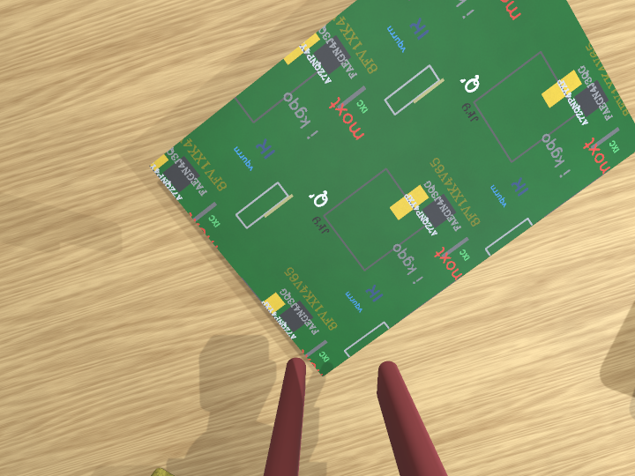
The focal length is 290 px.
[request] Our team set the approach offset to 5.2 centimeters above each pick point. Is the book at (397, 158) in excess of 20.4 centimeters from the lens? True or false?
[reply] false
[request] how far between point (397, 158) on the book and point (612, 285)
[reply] Straight line: 18.5 centimeters.
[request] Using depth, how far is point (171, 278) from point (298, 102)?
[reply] Somewhere around 14 centimeters.
